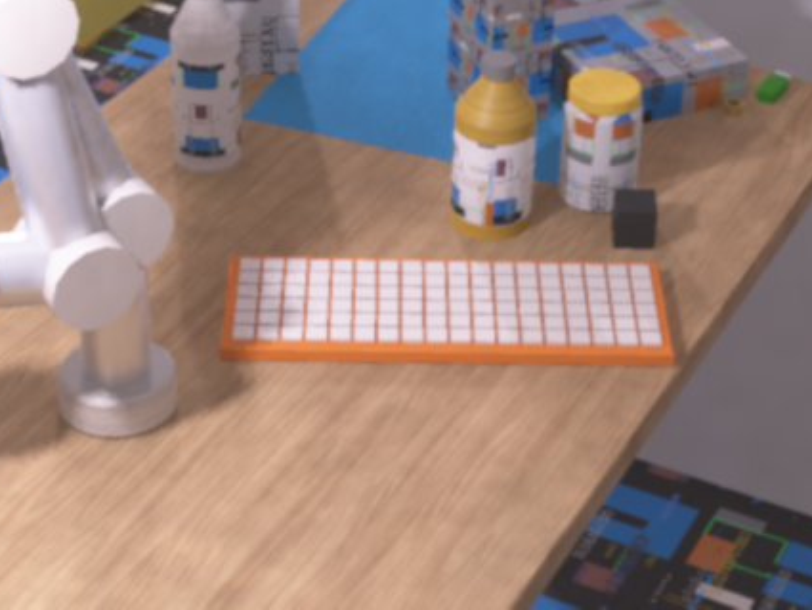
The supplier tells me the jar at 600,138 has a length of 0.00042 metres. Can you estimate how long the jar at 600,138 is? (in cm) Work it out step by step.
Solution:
0.00042 metres can't be right, so I'll go by the picture.
Depth ≈ 194.0 cm
Edge pixels: (595, 213), (606, 70)
Size in pixels = √((606 - 595)² + (213 - 70)²) = 143 px
Focal length ≈ 2230 px
Physical size = depth × size in pixels / focal length = 194.0 × 143 / 2230 = 12.4 cm
